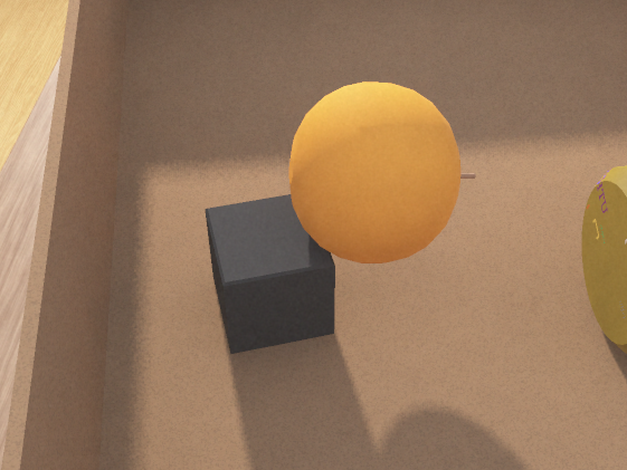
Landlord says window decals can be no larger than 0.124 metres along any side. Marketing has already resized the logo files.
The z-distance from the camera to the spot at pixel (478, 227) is 0.514 metres.
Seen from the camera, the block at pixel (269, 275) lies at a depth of 0.422 metres.
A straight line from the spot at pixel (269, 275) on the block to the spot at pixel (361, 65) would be 0.243 metres long.
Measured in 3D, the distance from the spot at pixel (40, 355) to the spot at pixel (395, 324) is 0.199 metres.
